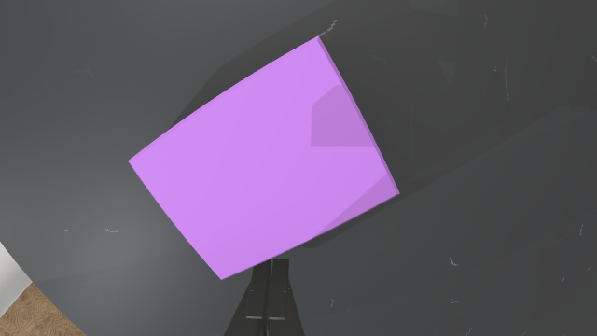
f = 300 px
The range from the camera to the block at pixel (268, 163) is 8.8 centimetres.
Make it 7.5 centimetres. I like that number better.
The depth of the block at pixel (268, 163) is 8.8 centimetres.
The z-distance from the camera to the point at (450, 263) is 14.2 centimetres.
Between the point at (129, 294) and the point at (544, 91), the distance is 25.2 centimetres.
